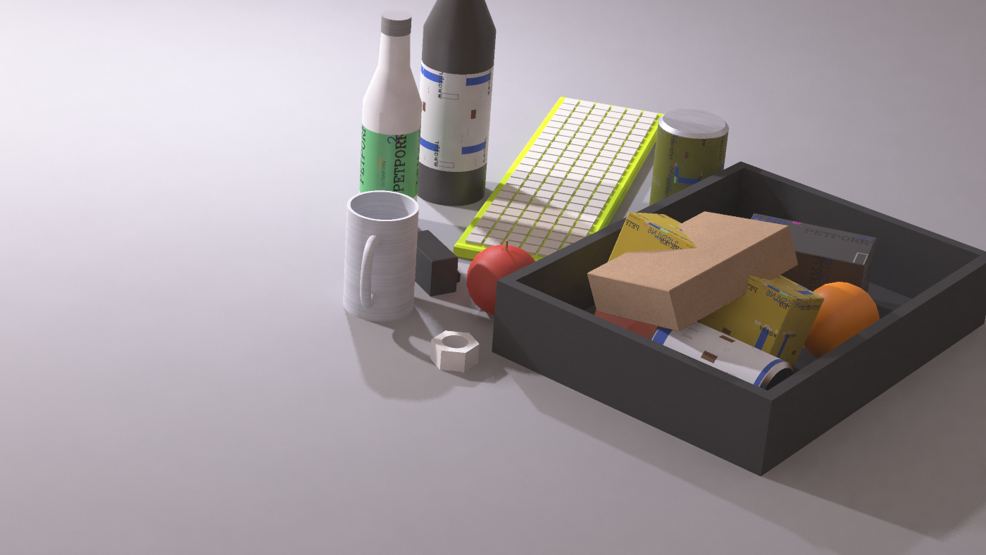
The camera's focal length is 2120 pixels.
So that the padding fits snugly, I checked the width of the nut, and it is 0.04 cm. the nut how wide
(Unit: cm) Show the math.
0.04 cm can't be right, so I'll go by the picture.
Depth ≈ 193.5 cm
Edge pixels: (431, 349), (478, 353)
Span in pixels = √((478 − 431)² + (353 − 349)²) = 47 px
True span = depth × span in pixels ÷ focal length = 193.5 × 47 ÷ 2120 = 4.3 cm
